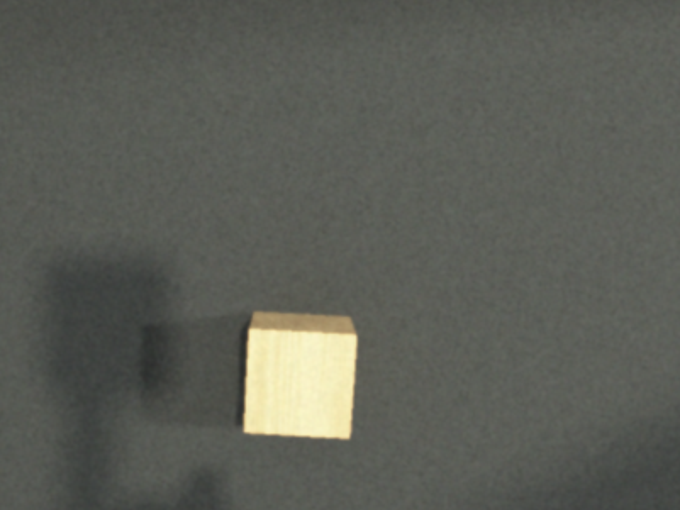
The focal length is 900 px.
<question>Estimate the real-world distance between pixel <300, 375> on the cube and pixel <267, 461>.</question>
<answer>74 mm</answer>
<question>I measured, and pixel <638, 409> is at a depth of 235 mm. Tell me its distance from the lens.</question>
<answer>235 mm</answer>
